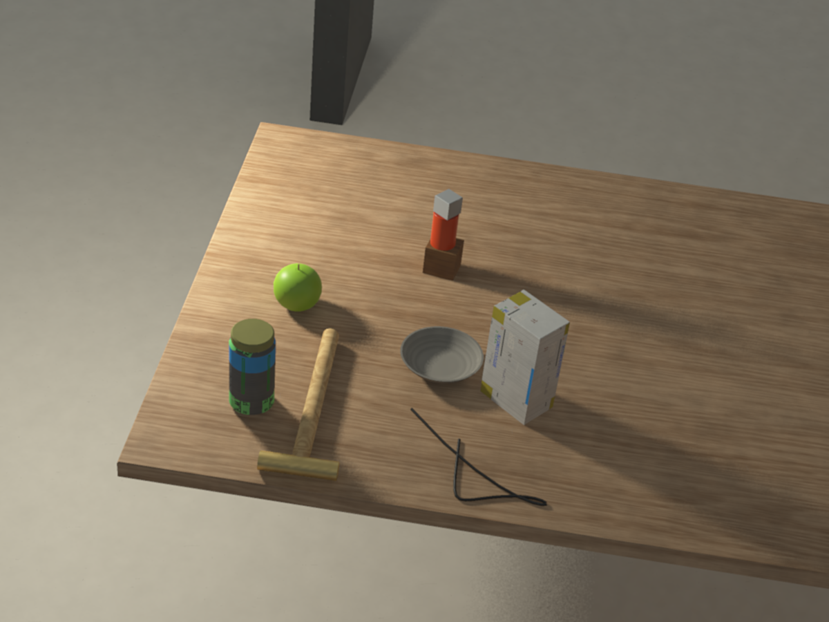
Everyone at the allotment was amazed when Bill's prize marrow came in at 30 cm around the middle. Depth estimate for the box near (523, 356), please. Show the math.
True size ≈ 10.9 cm
Endpoints: (487, 350), (561, 364)
Apparent size = √((561 - 487)² + (364 - 350)²) = 75 px
Focal length ≈ 1390 px
Depth = focal length · true size / apparent size = 1390 · 10.9 / 75 = 202.0 cm
